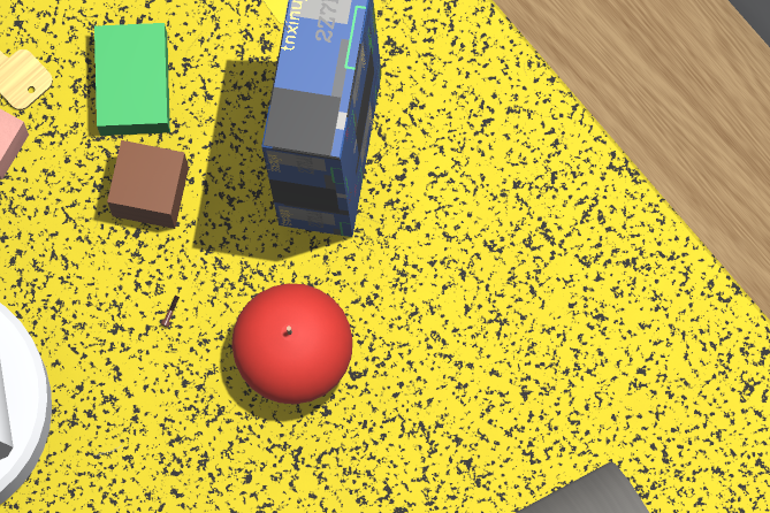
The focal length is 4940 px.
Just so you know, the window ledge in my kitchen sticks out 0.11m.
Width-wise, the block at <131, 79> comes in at 0.04m.
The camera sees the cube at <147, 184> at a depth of 2.6m.
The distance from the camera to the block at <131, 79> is 2.63m.
